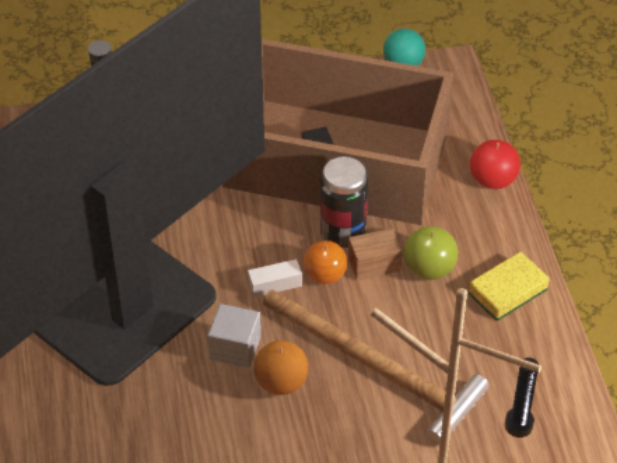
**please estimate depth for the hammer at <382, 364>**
2.09 meters

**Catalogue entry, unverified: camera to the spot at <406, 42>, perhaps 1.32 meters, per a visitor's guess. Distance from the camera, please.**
2.44 meters

